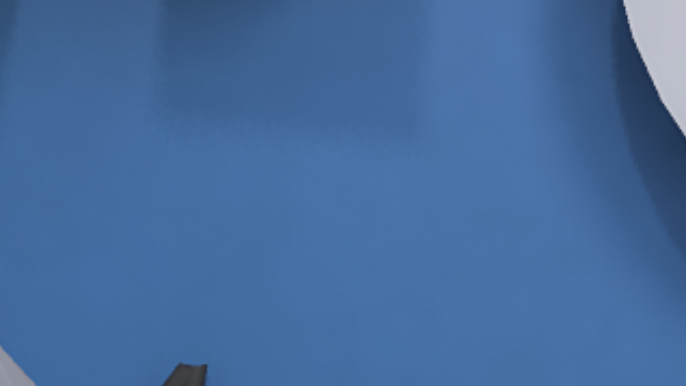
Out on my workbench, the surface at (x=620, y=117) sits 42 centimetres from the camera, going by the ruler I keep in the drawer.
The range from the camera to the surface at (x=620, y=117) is 42 centimetres.
